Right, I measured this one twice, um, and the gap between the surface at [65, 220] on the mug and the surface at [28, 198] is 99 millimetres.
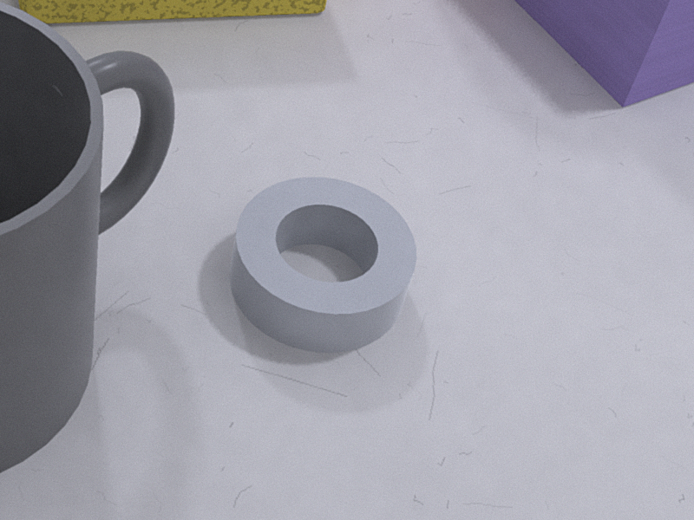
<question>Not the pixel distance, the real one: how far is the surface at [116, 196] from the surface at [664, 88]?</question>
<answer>278 millimetres</answer>
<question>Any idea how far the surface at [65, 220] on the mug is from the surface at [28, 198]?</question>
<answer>99 millimetres</answer>
